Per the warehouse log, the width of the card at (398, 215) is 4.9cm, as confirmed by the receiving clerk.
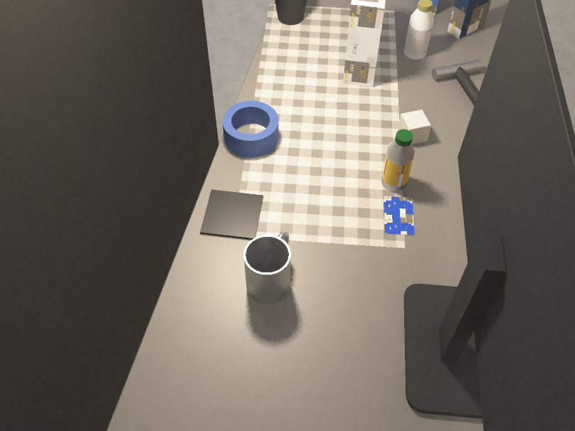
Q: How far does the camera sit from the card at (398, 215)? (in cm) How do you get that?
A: True span ≈ 4.9 cm (as stated)
Edge pixels: (384, 215), (413, 215)
Apparent span = 413 - 384 = 29 px
Focal length ≈ 630 px
Distance = focal length · true span / apparent span = 630 · 4.9 / 29 = 106.4 cm
